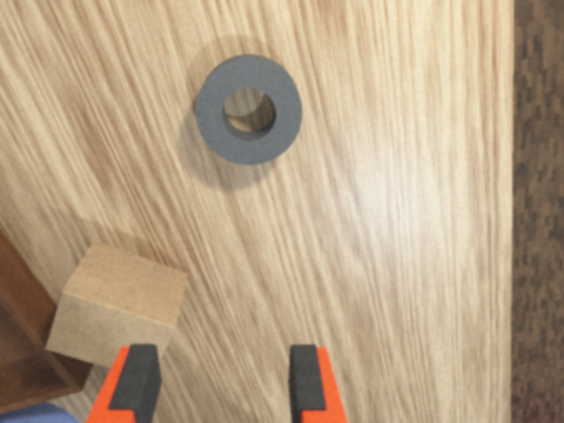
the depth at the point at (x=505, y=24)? about 26.1 cm
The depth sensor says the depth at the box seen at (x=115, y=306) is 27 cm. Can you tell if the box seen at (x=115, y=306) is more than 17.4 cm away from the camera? yes
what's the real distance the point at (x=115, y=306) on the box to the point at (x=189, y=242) about 7.1 cm
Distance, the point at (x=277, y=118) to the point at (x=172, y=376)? about 25.2 cm
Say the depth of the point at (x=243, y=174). about 29.6 cm
